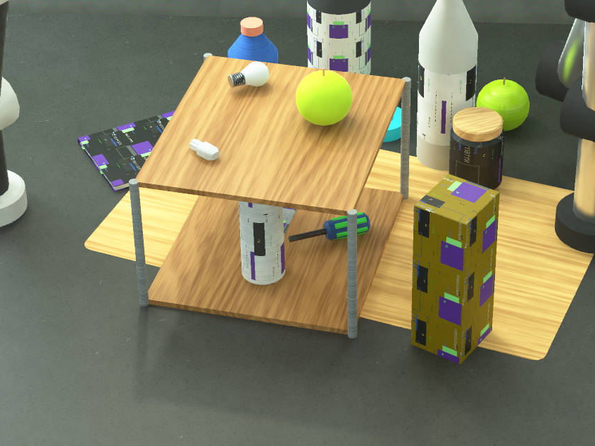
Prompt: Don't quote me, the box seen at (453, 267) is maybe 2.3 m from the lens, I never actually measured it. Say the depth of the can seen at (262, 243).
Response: 2.18 m

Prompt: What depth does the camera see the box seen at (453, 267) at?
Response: 2.03 m

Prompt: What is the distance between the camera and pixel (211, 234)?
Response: 2.31 m

